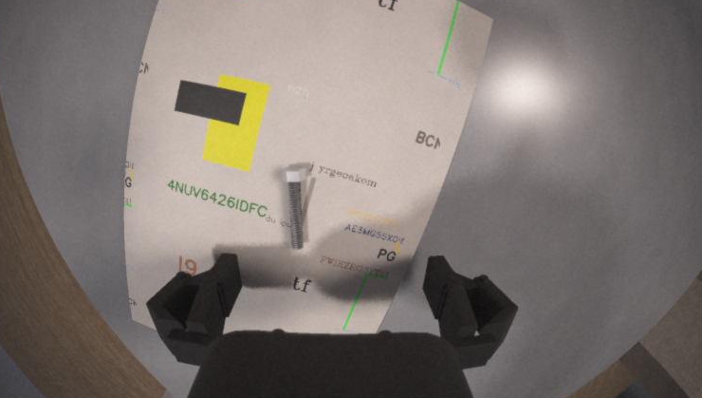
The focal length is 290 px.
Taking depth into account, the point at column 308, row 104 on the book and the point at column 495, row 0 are 0.12 m apart.
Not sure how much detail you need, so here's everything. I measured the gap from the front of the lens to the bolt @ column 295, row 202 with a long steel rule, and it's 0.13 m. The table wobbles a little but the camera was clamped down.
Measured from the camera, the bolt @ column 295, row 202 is 0.13 m away.
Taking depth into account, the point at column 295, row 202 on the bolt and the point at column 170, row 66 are 0.09 m apart.
